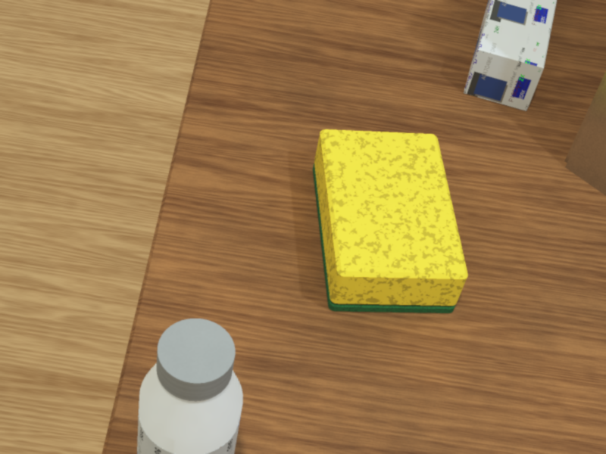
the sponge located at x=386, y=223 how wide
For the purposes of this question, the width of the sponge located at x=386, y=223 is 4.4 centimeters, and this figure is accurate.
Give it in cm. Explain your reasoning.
True size ≈ 4.4 cm (your figure)
Answer: 4.4 cm
